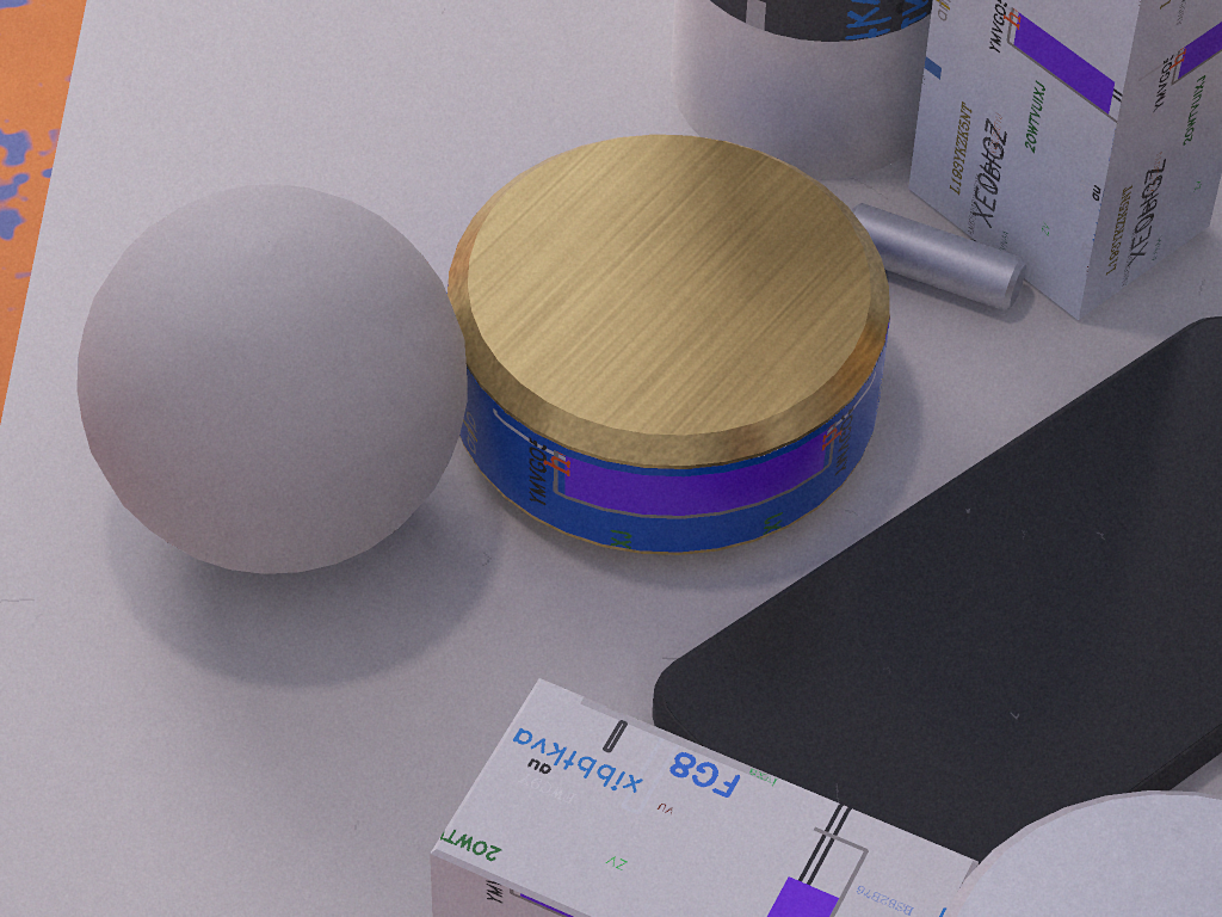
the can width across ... 8.1 centimeters
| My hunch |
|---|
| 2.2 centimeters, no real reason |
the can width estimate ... 8.1 centimeters
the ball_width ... 7 centimeters
